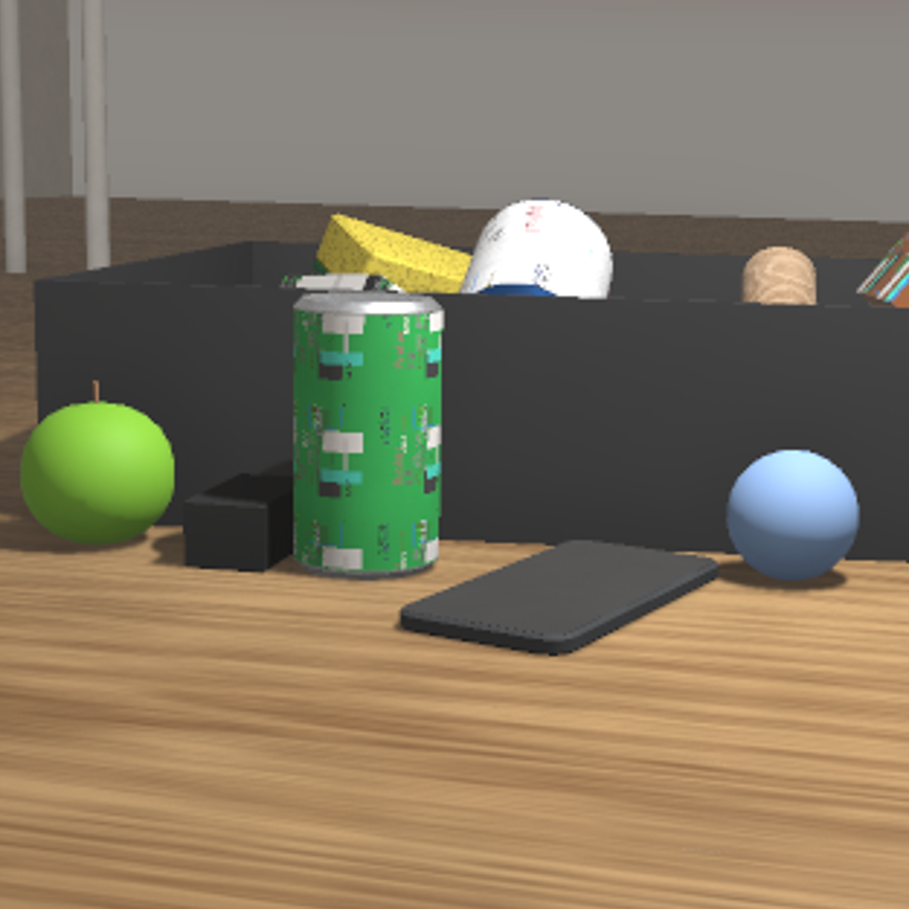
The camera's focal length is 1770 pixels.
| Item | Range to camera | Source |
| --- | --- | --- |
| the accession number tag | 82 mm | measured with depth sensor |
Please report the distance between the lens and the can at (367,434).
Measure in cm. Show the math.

Real size ≈ 12.4 cm
Edges: (367, 294), (367, 579)
Apparent size = 579 - 294 = 285 px
Depth = focal length × real size / apparent size = 1770 × 12.4 / 285 = 77.0 cm
